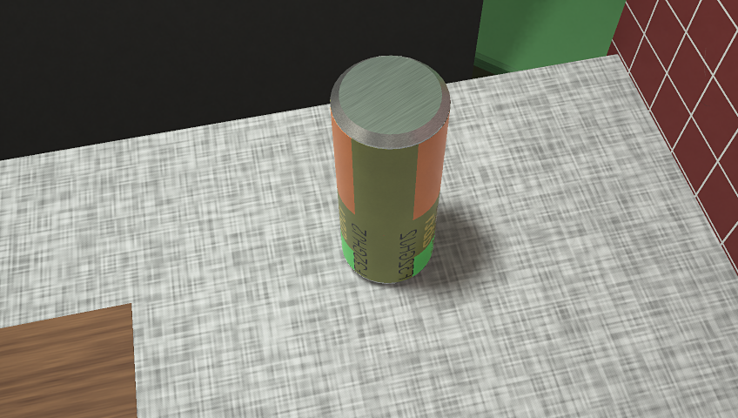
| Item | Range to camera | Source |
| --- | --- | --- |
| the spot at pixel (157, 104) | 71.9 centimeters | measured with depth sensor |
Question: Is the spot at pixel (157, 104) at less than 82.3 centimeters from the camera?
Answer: yes

